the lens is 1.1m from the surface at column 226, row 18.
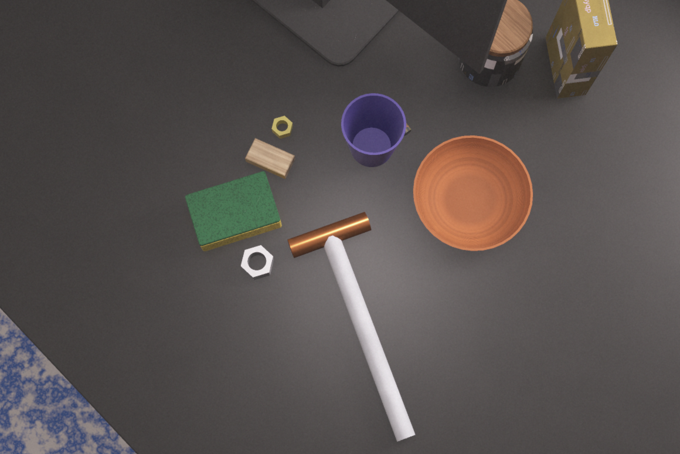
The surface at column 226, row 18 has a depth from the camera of 1.1m.
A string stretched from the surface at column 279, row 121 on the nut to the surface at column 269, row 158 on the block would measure 0.04m.
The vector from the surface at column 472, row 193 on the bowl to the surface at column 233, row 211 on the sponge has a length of 0.24m.
